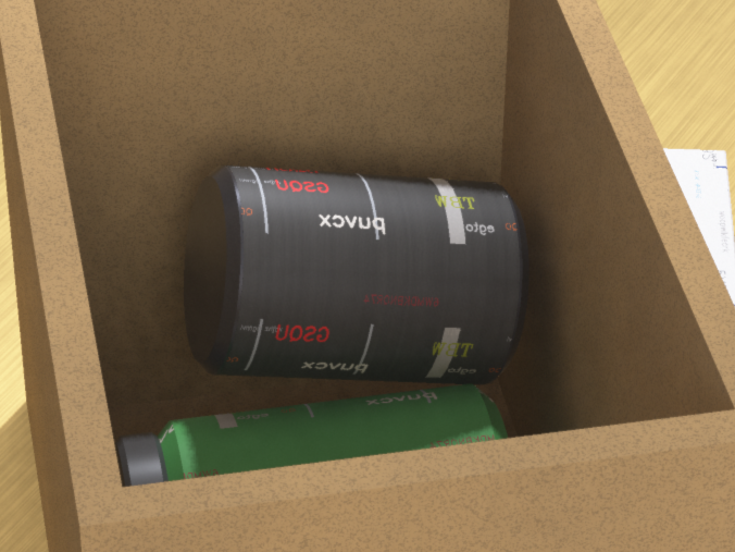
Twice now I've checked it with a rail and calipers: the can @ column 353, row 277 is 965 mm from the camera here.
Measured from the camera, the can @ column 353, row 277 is 965 mm away.
